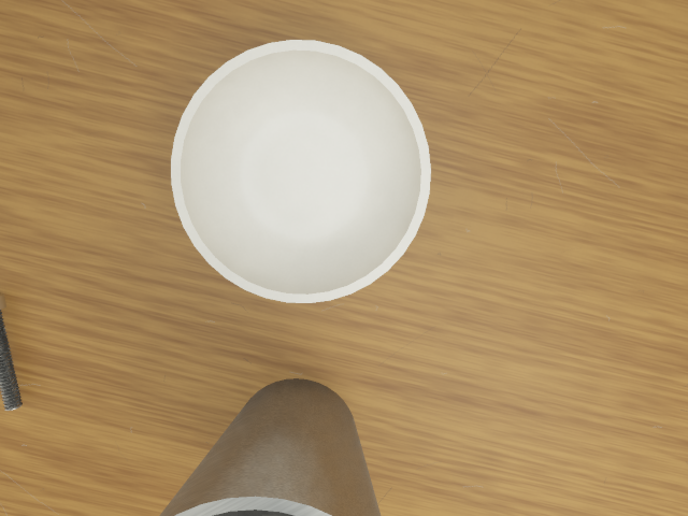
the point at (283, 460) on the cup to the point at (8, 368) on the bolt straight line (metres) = 0.125
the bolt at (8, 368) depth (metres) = 0.186
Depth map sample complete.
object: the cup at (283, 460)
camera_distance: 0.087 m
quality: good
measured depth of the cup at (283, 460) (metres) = 0.087
